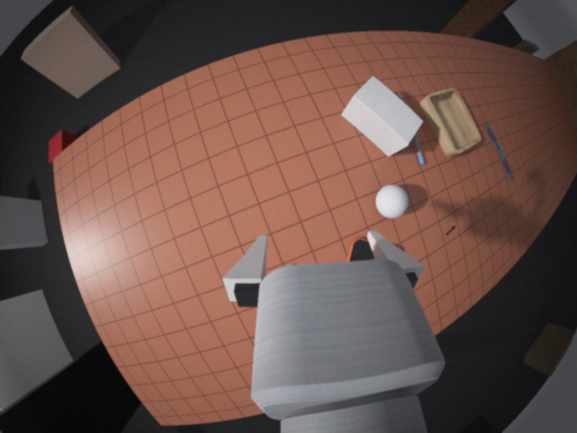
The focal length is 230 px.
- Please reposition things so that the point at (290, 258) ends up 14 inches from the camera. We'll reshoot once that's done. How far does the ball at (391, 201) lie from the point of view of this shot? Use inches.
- Around 9.9 inches.
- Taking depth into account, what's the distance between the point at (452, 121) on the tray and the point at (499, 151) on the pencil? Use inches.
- Around 5.7 inches.
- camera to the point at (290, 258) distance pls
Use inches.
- Around 11.1 inches.
